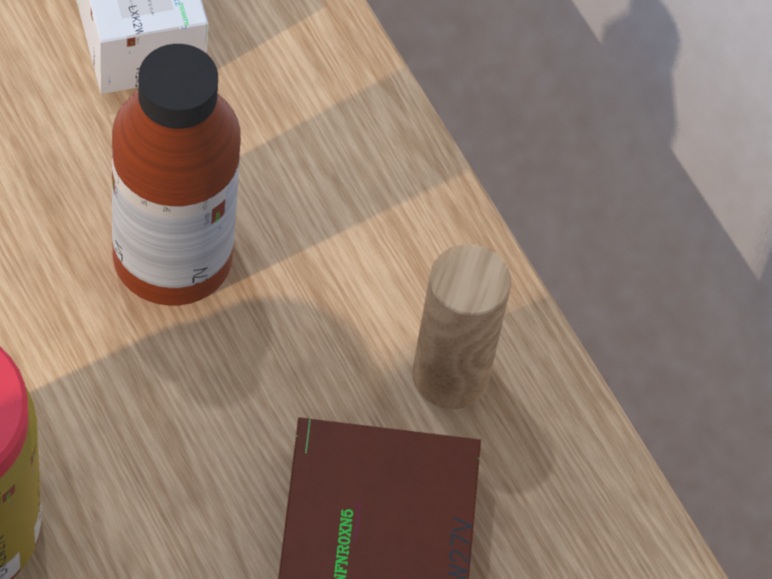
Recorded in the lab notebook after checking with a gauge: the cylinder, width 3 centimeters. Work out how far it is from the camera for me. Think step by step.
True size = 3.0 cm (given)
Edges: (421, 317), (498, 335)
Apparent size = √((498 − 421)² + (335 − 317)²) = 79 px
Focal length ≈ 2960 px
Depth = focal length × true size / apparent size = 2960 × 3.0 / 79 = 112.4 cm
